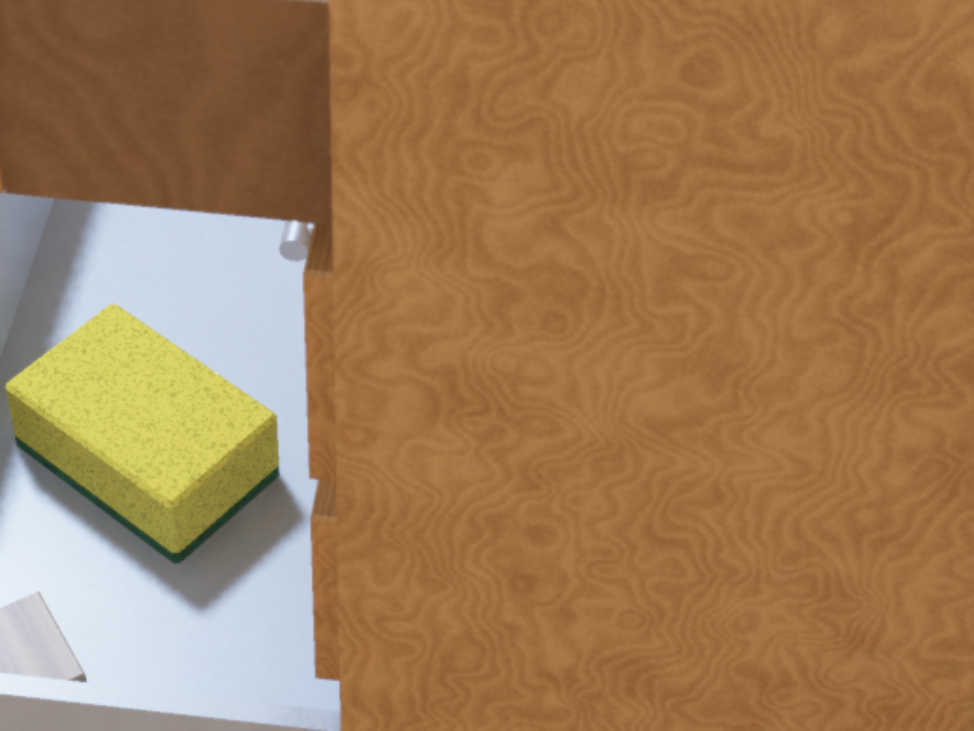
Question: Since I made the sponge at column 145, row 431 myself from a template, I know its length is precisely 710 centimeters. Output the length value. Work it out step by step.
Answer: 710 centimeters can't be right, so I'll go by the picture.
Depth ≈ 86.9 cm
Opposite edges: (45, 353), (245, 504)
Span in the image = sqrt((245 - 45)^2 + (504 - 353)^2) = 251 px
Focal length ≈ 2120 px
Actual span = depth * span in the image / focal length = 86.9 * 251 / 2120 = 10.3 cm
